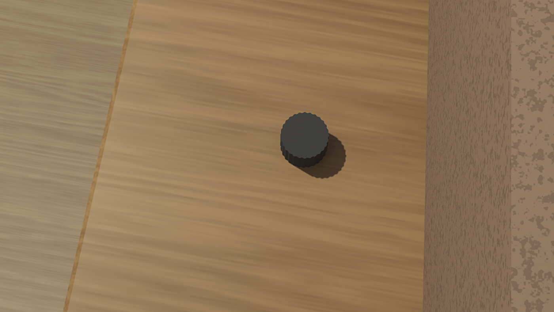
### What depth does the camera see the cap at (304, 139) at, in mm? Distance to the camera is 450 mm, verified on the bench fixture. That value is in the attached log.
450 mm

